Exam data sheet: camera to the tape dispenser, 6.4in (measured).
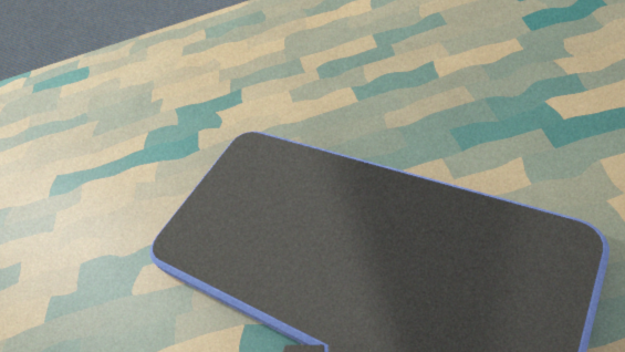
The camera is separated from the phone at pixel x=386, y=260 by 6.2in.
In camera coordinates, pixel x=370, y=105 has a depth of 8.5in.
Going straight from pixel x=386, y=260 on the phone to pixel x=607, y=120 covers 4.1in.
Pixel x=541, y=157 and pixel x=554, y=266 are 2in apart.
